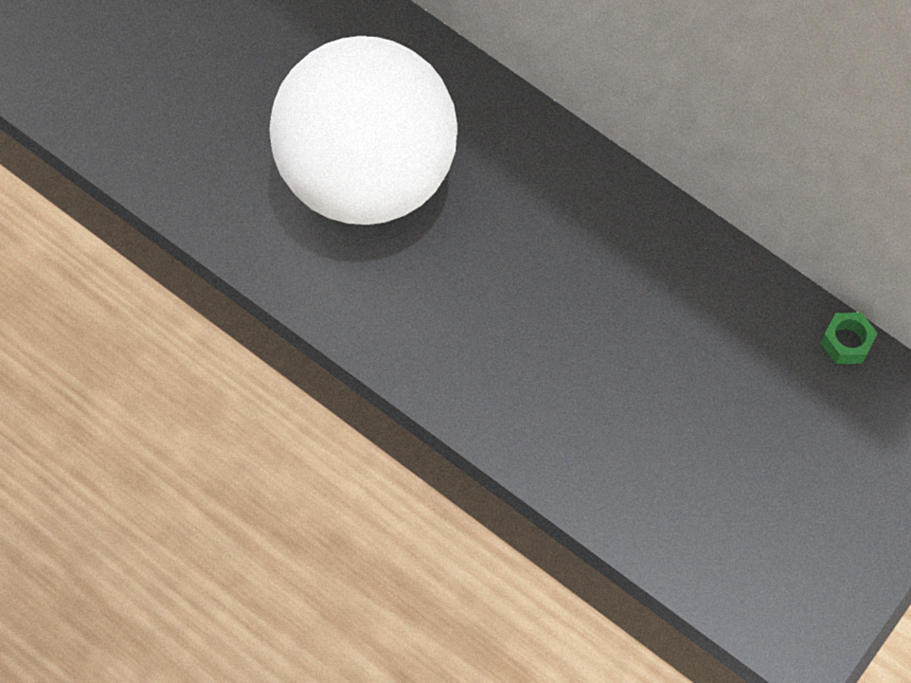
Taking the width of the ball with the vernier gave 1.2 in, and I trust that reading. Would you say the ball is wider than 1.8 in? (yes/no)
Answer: No
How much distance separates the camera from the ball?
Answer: About 10.8 in
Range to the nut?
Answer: About 11.4 in
